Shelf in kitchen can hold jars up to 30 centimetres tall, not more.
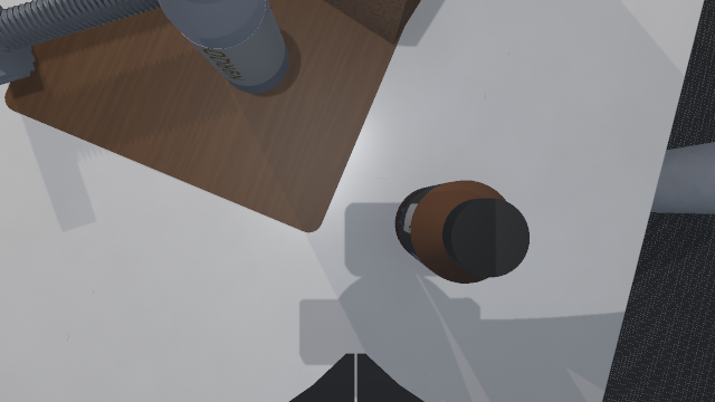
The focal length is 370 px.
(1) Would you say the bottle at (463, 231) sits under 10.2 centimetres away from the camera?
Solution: no
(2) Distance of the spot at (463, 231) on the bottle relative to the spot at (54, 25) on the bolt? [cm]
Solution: 24
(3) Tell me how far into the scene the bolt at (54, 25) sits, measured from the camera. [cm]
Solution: 20.2
